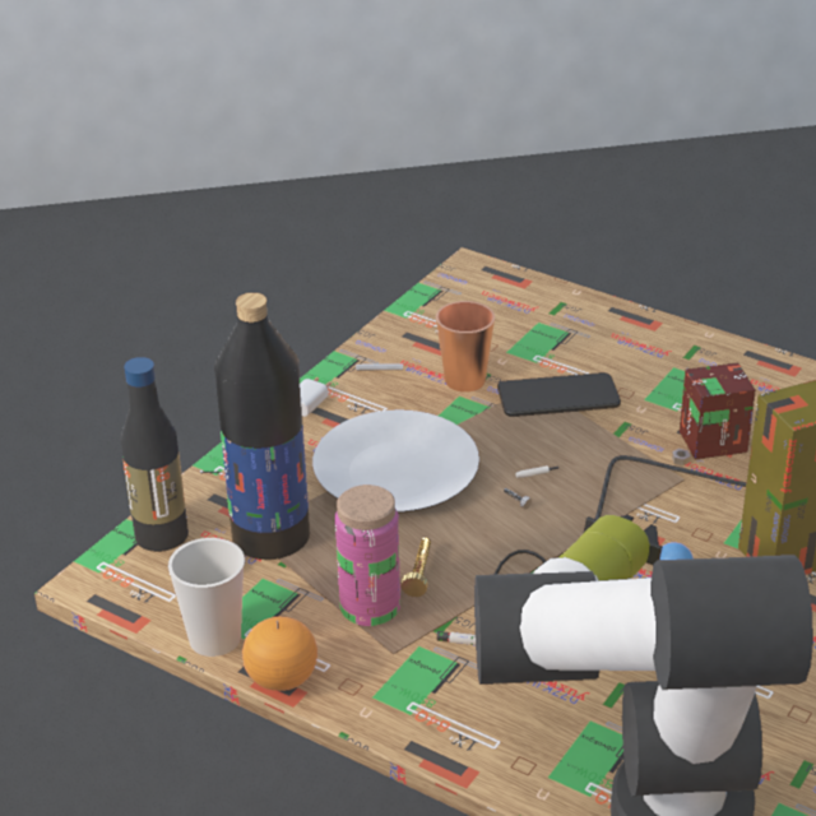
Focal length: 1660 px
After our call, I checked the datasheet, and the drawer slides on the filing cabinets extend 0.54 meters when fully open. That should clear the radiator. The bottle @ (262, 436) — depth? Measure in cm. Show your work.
Physical size ≈ 8.5 cm
Opposite edges: (221, 429), (302, 423)
Apparent size = √((302 − 221)² + (429 − 423)²) = 81 px
Distance = focal length × physical size ÷ apparent size = 1660 × 8.5 ÷ 81 = 174.2 cm
